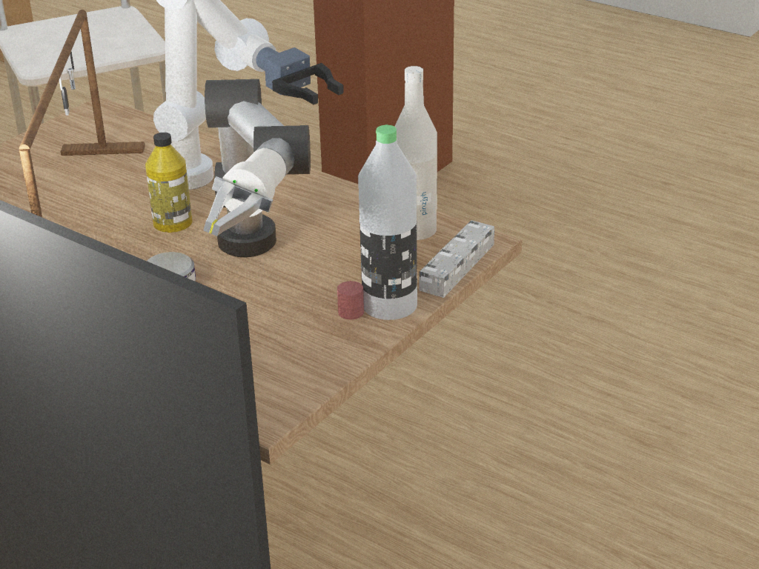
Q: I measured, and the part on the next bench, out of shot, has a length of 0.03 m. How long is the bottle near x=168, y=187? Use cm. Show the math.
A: Depth ≈ 226.2 cm
Edge pixels: (161, 133), (174, 232)
Apparent size = √((174 - 161)² + (232 - 133)²) = 100 px
Focal length ≈ 1310 px
Physical size = depth · apparent size / focal length = 226.2 · 100 / 1310 = 17.3 cm
